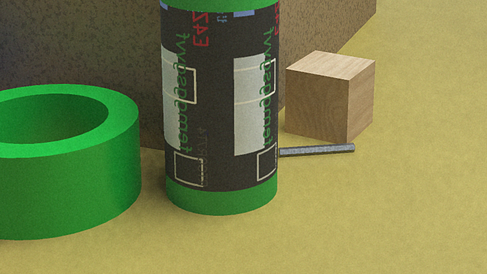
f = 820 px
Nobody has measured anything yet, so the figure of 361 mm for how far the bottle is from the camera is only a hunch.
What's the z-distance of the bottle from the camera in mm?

438 mm.

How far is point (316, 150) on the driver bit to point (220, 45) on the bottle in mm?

139 mm.

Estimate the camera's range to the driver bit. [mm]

546 mm.

